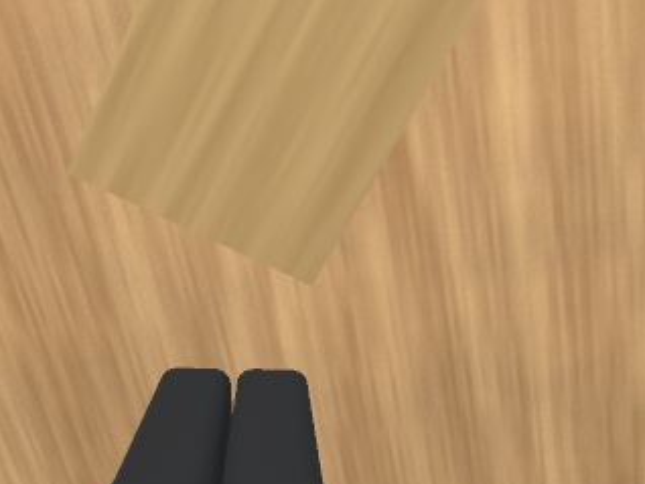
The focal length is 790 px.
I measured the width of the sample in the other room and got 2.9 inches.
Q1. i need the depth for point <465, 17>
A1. 4.7 inches

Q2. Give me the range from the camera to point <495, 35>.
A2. 7.3 inches

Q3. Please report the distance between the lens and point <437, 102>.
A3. 7.6 inches

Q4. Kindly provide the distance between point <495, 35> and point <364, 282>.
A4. 2.8 inches

